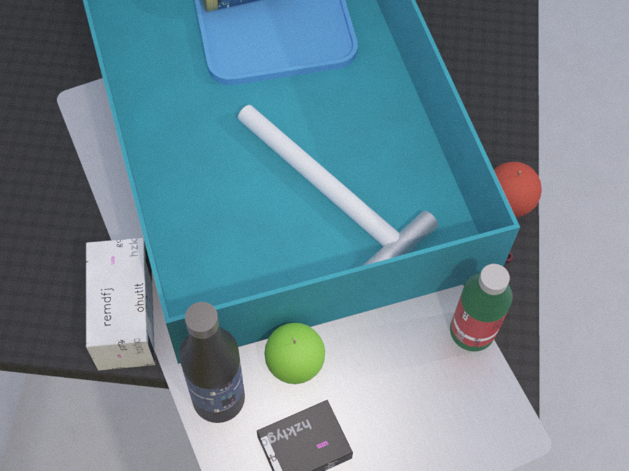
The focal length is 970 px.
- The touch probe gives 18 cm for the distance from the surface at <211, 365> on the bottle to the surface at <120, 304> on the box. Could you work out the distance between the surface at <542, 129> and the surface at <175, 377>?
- 137.7 cm
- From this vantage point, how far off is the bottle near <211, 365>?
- 97.2 cm
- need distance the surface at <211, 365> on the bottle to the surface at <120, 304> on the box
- 18 cm
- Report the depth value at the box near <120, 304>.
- 109.8 cm
